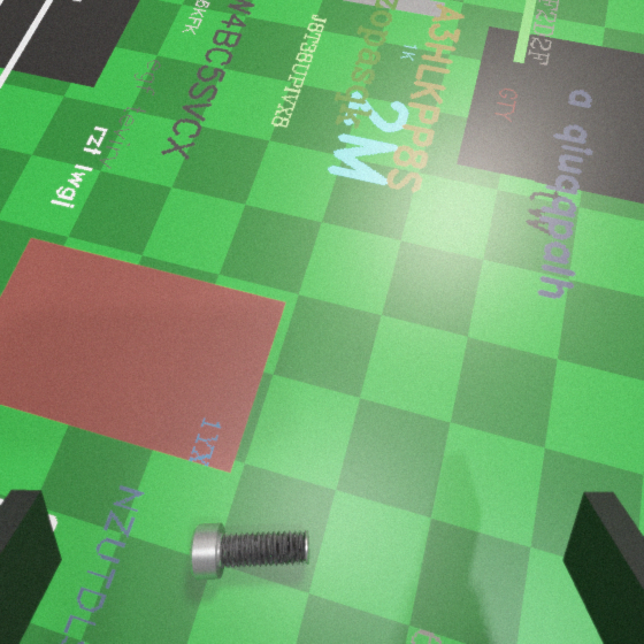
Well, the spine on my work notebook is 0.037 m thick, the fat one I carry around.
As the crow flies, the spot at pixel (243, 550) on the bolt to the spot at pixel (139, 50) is 0.17 m.
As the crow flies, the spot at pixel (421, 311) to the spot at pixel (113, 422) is 0.091 m.
